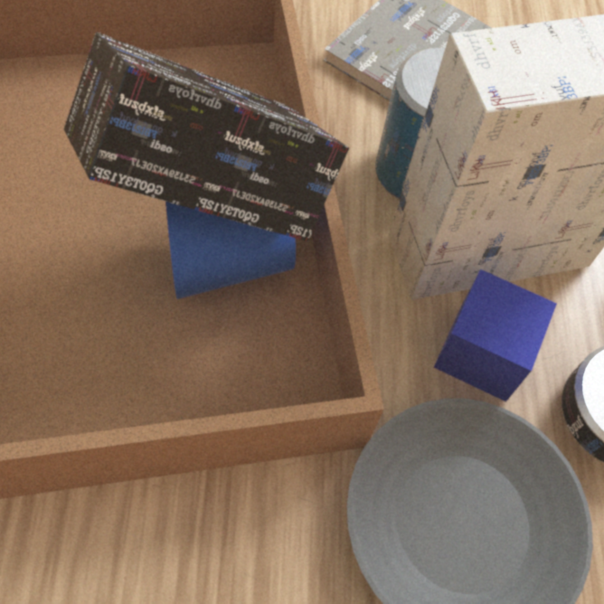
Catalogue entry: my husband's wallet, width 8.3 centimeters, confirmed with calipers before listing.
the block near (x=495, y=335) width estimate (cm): 5.9
